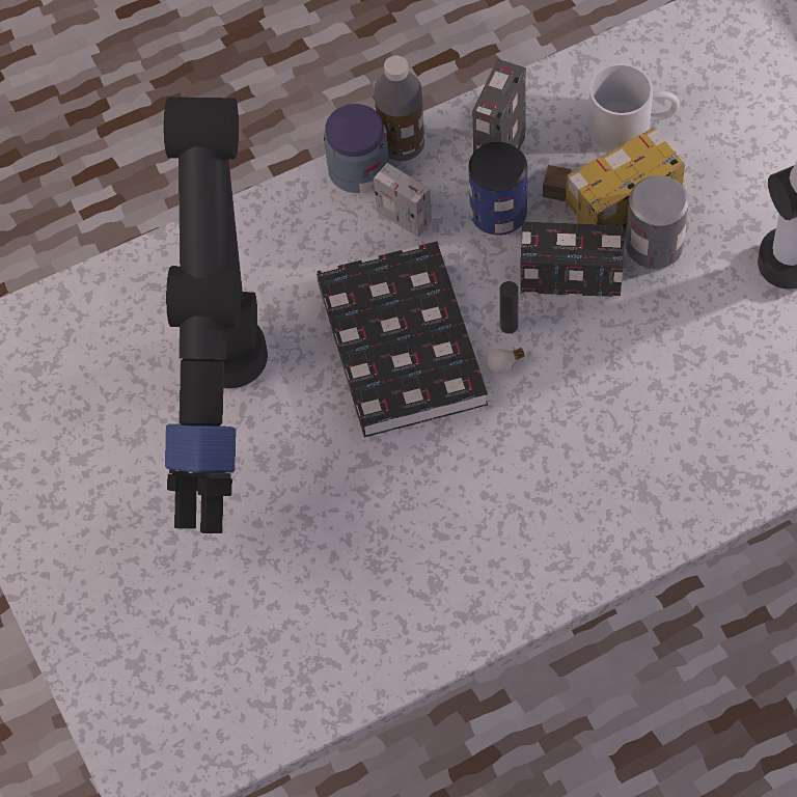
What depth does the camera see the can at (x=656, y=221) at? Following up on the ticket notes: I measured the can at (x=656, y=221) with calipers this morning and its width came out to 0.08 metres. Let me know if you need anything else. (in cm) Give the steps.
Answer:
Physical size = 8.0 cm (your figure)
Edges: (628, 219), (685, 224)
Size in the image = sqrt((685 - 628)^2 + (224 - 219)^2) = 57 px
Focal length ≈ 2320 px
Distance = focal length * physical size / size in the image = 2320 * 8.0 / 57 = 325.6 cm
